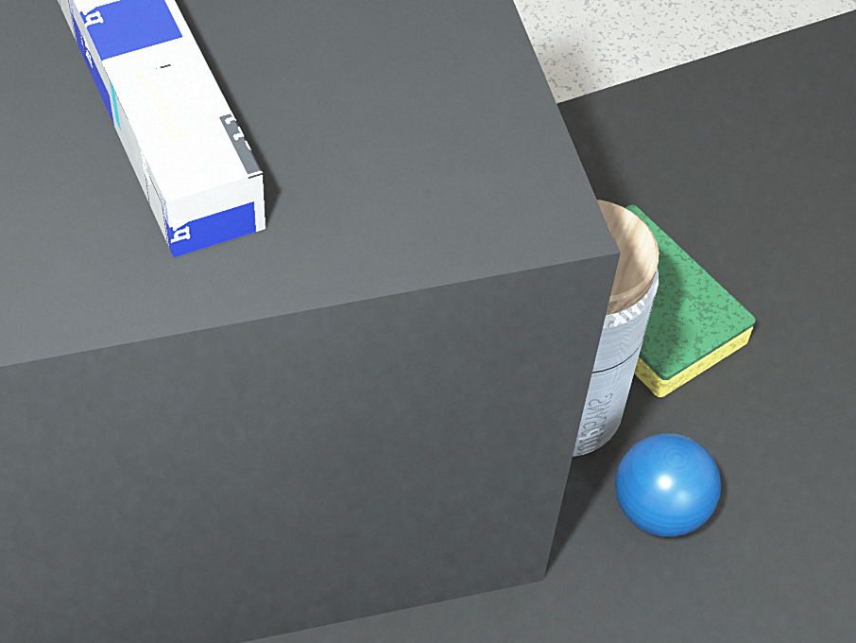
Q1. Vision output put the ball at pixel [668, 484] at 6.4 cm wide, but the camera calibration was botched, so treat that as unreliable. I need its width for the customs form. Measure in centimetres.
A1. 5.5

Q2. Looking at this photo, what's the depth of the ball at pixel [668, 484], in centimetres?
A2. 85.1

